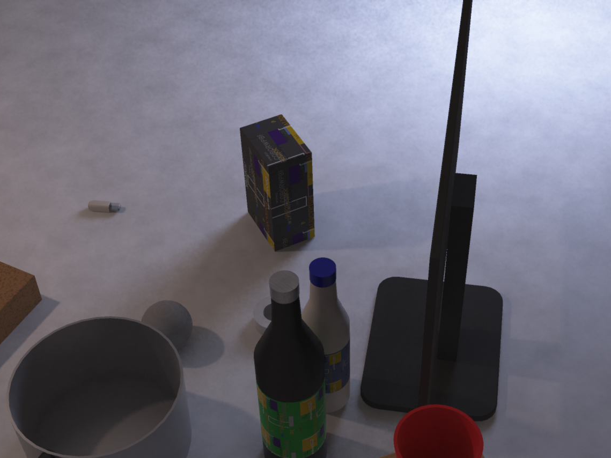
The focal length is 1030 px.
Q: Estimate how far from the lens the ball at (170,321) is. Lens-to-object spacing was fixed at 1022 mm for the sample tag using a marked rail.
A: Roughly 1309 mm.
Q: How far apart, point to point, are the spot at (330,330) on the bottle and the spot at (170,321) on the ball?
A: Roughly 242 mm.
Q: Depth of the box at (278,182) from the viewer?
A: Roughly 1390 mm.
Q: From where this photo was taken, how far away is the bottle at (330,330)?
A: Roughly 1173 mm.
